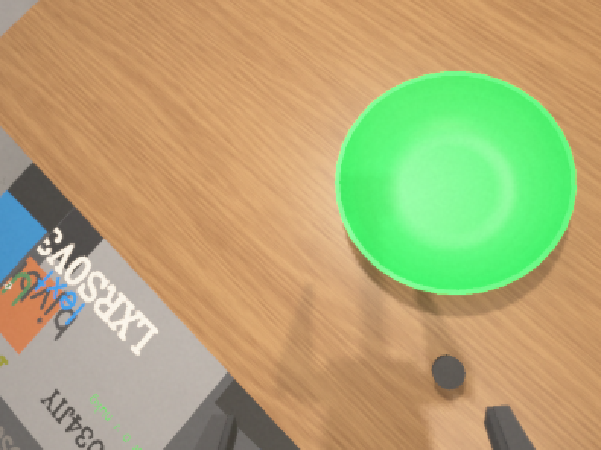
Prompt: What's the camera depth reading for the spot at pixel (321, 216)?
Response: The distance from the camera to the spot at pixel (321, 216) is 31 centimeters.

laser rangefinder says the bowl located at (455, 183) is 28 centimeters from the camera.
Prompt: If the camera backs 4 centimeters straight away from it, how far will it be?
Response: Going by the figure you gave, it's 32 centimeters.

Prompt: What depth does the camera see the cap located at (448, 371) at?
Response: The distance between the lens and the cap located at (448, 371) is 24 centimeters.

